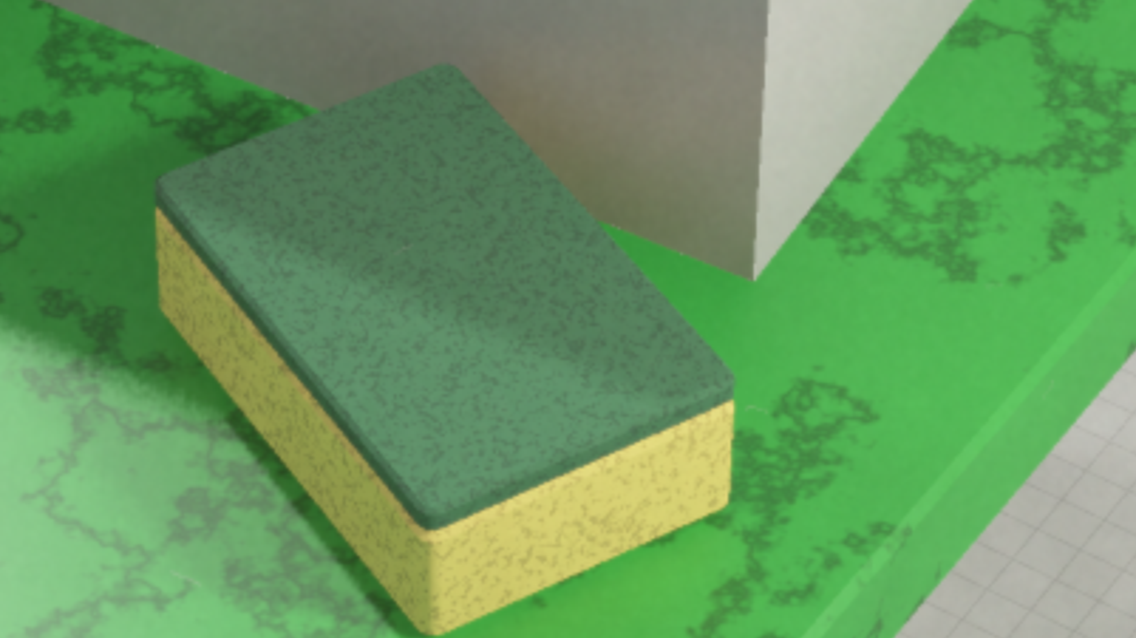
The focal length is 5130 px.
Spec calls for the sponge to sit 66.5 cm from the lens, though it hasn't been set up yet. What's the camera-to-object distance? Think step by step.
Physical size ≈ 10.6 cm
Edges: (275, 127), (616, 552)
Size in pixels = sqrt((616 - 275)^2 + (552 - 127)^2) = 545 px
Distance from the camera = focal length * physical size / size in pixels = 5130 * 10.6 / 545 = 99.8 cm
